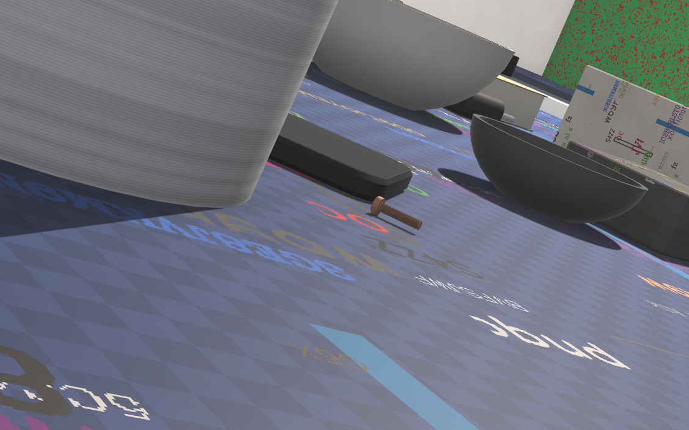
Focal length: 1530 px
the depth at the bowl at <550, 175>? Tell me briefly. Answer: 0.65 m or so.
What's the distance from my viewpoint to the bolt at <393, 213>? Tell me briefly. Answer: The depth is 0.465 m.
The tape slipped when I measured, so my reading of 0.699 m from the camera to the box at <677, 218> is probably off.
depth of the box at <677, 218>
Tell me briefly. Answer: The depth is 0.708 m.
